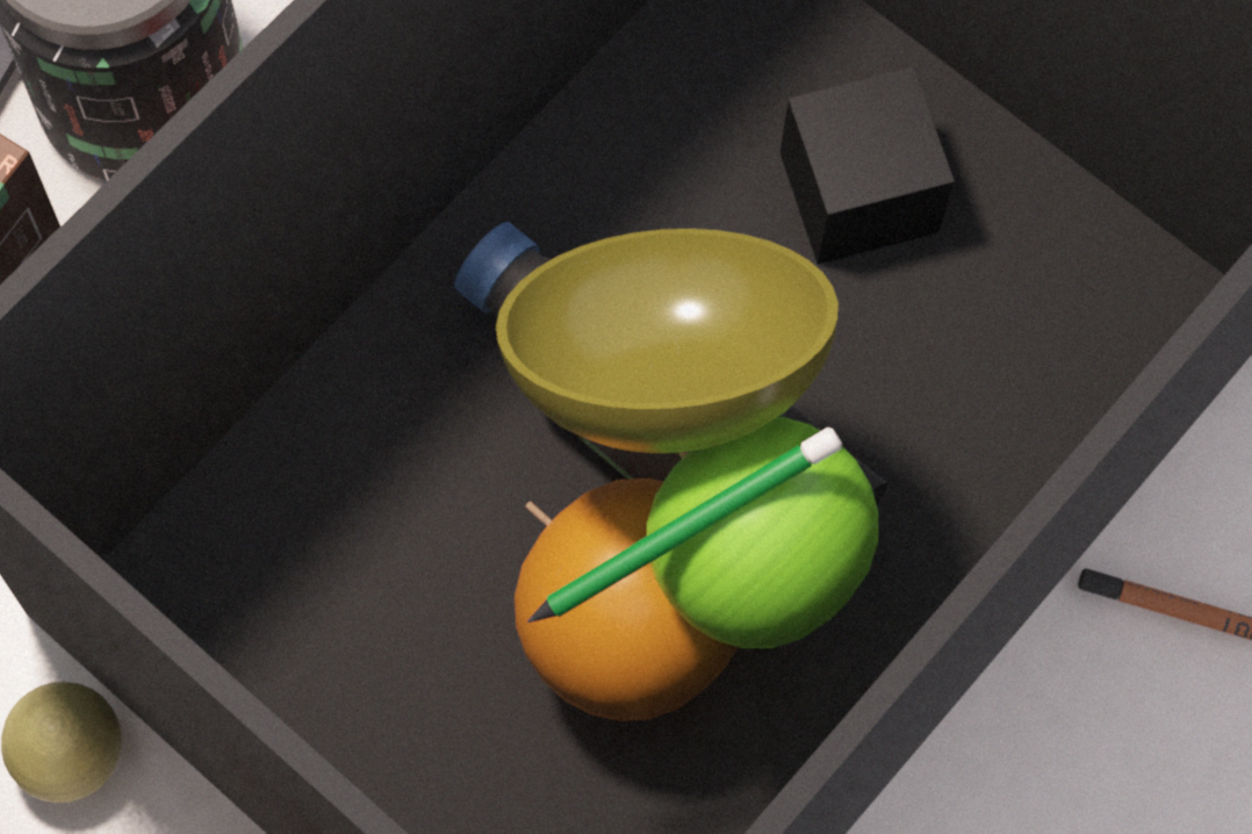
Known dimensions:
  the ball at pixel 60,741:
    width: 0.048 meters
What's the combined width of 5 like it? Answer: 0.24 meters
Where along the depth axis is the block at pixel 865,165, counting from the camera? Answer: Approximately 1.219 meters
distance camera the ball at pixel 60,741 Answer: Approximately 1.141 meters
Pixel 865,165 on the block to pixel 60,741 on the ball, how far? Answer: Approximately 0.411 meters
